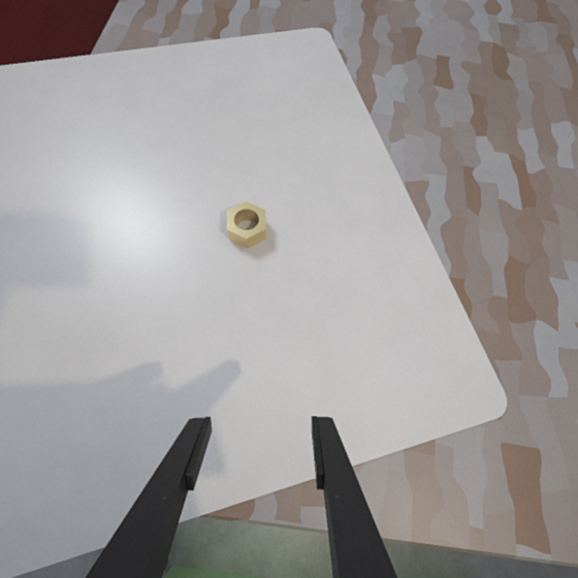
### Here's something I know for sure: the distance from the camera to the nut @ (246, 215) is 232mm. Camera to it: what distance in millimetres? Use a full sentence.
The distance between the lens and the nut @ (246, 215) is 232mm.

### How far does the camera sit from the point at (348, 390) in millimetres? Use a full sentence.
The distance from the camera to the point at (348, 390) is 198mm.

